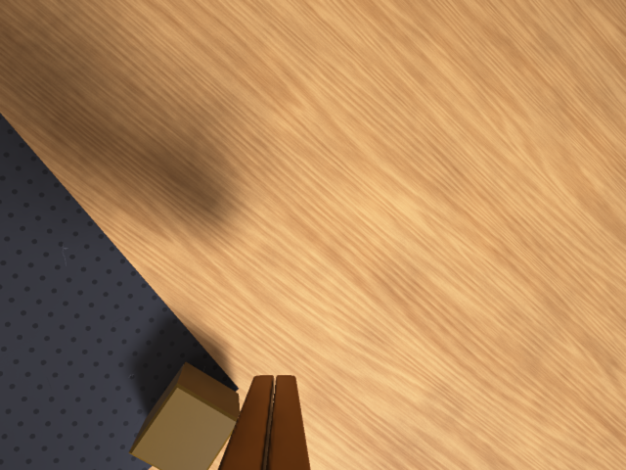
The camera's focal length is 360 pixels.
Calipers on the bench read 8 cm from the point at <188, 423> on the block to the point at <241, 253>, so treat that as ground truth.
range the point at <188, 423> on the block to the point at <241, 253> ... 8 cm
